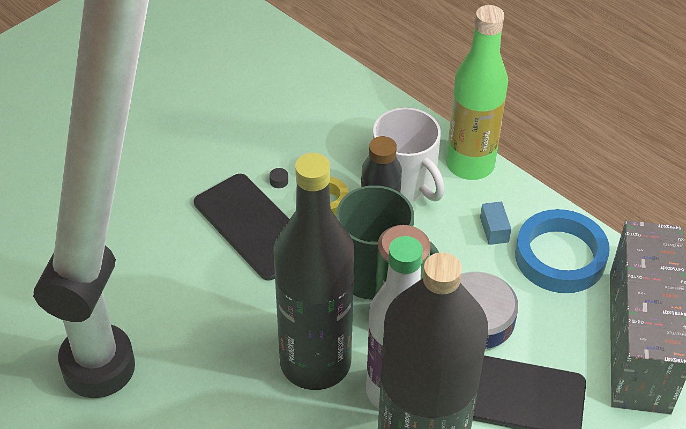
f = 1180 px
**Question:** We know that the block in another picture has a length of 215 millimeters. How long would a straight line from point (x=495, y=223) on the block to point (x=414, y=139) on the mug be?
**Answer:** around 153 millimeters

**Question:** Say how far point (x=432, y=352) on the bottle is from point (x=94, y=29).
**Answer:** around 371 millimeters

